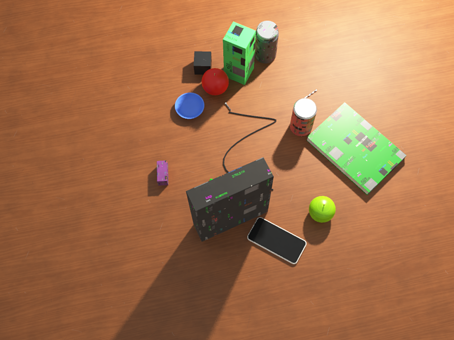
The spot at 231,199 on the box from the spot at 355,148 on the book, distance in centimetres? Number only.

48

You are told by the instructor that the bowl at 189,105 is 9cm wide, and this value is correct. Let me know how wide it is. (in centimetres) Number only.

9

